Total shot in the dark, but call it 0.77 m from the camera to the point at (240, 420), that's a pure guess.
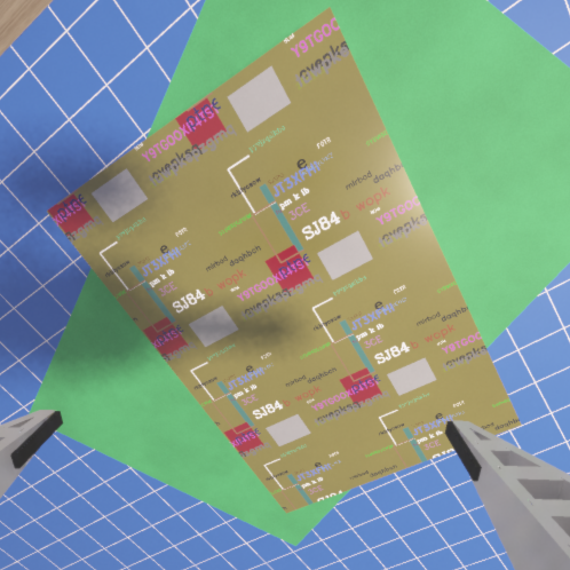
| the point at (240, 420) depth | 0.197 m. |
